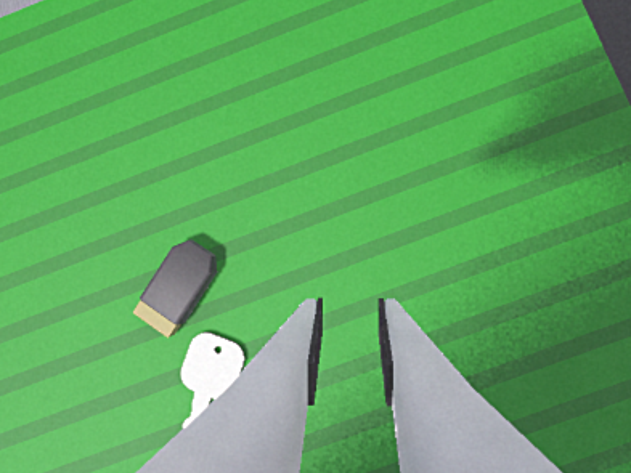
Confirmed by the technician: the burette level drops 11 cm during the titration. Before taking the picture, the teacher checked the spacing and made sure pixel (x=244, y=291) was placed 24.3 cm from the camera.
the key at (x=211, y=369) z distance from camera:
24.2 cm
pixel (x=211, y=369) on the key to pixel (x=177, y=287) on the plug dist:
3.5 cm
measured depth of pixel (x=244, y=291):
24.3 cm
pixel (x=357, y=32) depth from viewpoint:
23.6 cm
